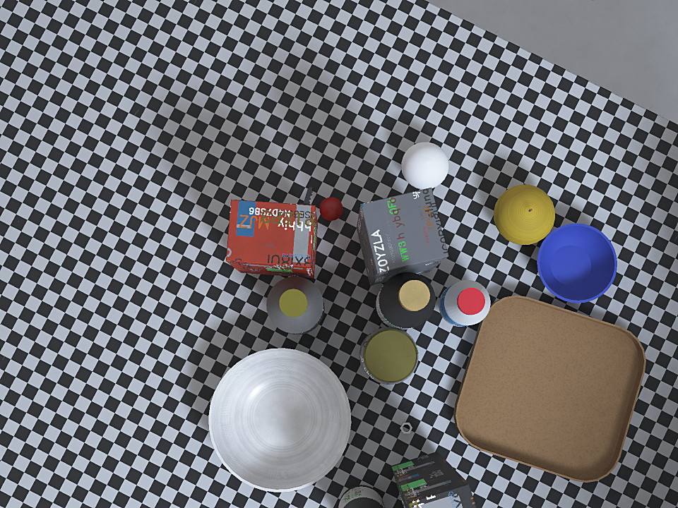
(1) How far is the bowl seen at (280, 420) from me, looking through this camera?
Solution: about 1175 millimeters
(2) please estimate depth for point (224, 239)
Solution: about 1200 millimeters
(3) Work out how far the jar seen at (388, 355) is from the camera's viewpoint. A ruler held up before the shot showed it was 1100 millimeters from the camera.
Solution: 1100 millimeters
